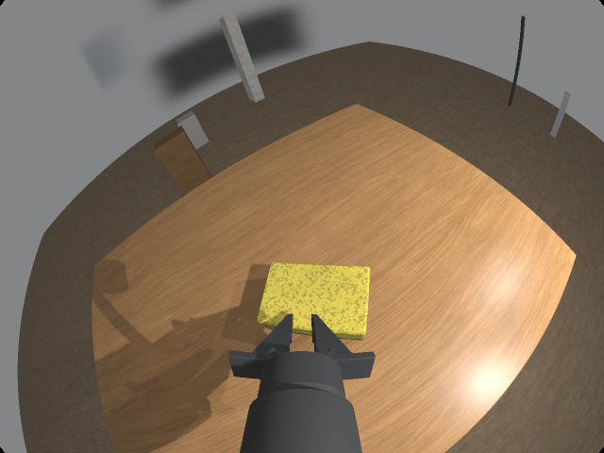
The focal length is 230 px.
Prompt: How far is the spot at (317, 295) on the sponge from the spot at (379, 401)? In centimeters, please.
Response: The vector from the spot at (317, 295) on the sponge to the spot at (379, 401) has a length of 13 centimeters.

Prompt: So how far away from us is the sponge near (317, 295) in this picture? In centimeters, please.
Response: The depth of the sponge near (317, 295) is 22.1 centimeters.

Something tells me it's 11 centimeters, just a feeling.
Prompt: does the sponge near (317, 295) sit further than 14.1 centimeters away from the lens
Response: yes

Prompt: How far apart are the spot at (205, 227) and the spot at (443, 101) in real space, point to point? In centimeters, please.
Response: The segment joining the spot at (205, 227) and the spot at (443, 101) has a length of 269.1 centimeters.

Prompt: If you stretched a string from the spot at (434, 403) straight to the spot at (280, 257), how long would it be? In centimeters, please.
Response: Between the spot at (434, 403) and the spot at (280, 257), the distance is 25.6 centimeters.

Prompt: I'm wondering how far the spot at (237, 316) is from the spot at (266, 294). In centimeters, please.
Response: The distance from the spot at (266, 294) to the spot at (237, 316) is 6.7 centimeters.

